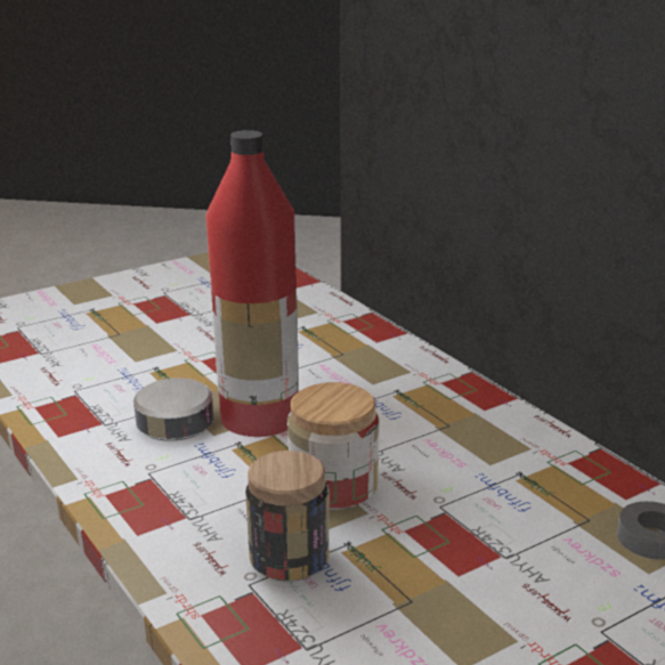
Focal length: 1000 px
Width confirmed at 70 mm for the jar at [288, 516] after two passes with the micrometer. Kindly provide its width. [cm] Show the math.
Physical size = 7.0 cm (from the question)
So the width is 7.0 cm.
